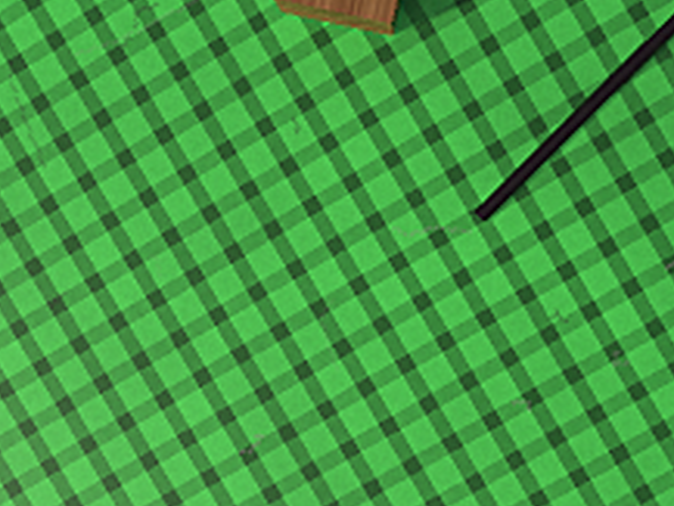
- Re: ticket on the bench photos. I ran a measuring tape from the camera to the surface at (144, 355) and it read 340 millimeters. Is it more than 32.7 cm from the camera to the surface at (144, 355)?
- Yes
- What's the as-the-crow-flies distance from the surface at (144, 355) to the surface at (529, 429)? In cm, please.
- Around 9 cm
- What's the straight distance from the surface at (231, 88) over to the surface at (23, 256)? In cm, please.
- Around 6.2 cm
